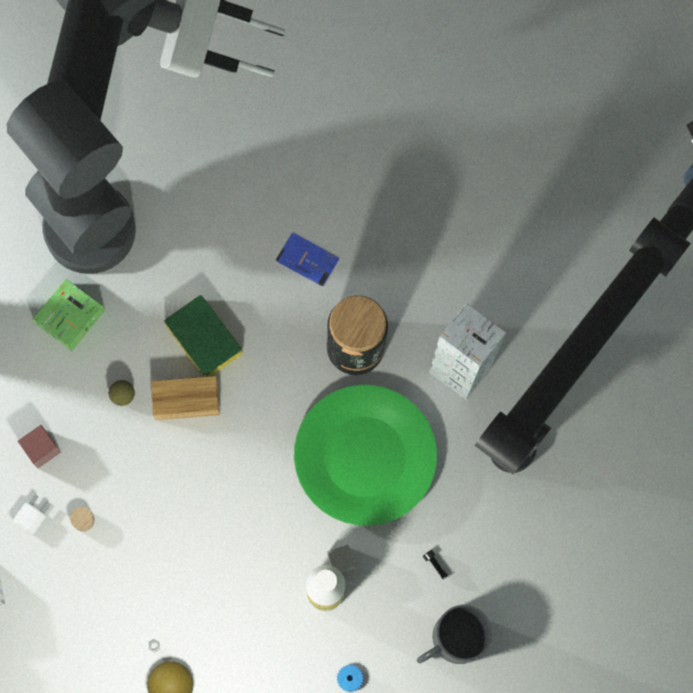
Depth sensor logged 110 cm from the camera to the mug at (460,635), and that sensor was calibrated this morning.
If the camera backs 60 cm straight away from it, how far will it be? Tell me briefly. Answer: That would be 170 cm.
